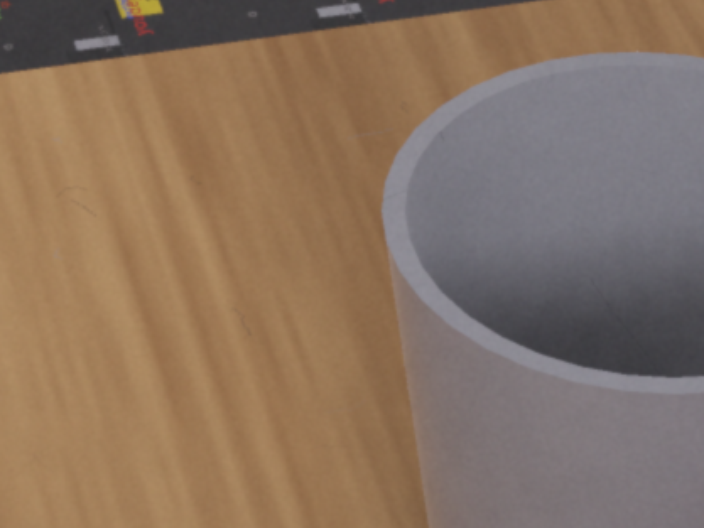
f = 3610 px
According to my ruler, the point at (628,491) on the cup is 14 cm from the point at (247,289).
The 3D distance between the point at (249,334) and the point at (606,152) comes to 9 cm.
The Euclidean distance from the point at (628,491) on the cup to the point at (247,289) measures 14 cm.
